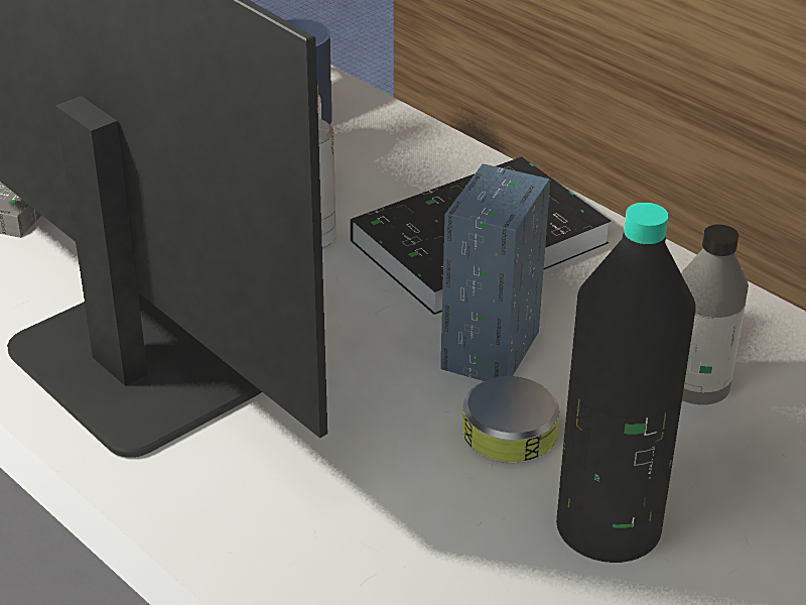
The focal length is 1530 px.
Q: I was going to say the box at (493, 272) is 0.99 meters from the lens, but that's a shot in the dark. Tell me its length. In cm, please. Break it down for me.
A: Depth ~ 140.5 cm
Edges: (483, 380), (499, 167)
Size in pixels = sqrt((499 - 483)**2 + (380 - 167)**2) = 214 px
Real size = depth * size in pixels / focal length = 140.5 * 214 / 1530 = 19.7 cm
